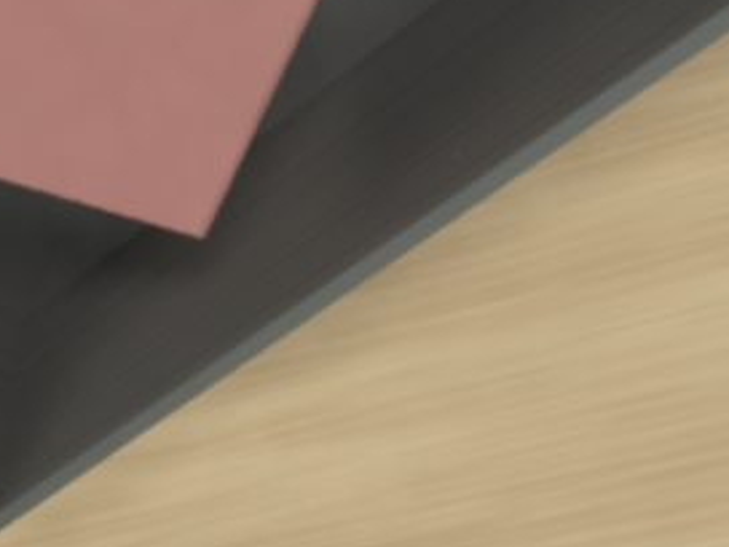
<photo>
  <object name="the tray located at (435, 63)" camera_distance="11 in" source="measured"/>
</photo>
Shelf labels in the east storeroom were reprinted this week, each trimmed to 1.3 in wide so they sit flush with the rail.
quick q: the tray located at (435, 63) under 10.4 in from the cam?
No.
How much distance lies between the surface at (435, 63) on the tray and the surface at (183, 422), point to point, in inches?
4.8 in.
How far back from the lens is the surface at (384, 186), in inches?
10.5 in.
